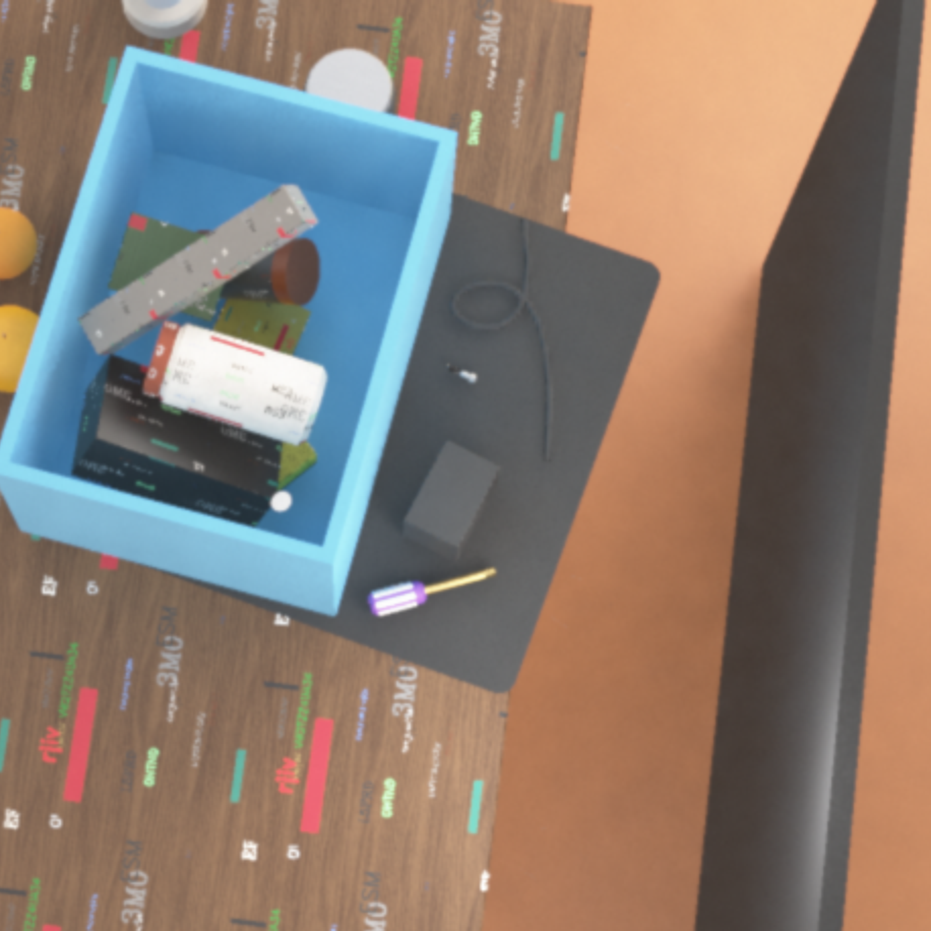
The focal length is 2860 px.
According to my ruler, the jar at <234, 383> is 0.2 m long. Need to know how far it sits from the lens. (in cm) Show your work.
True size = 20.0 cm (your figure)
Opposite edges: (152, 356), (317, 408)
Size in the image = sqrt((317 - 152)^2 + (408 - 356)^2) = 173 px
Depth = focal length * true size / size in the image = 2860 * 20.0 / 173 = 330.6 cm
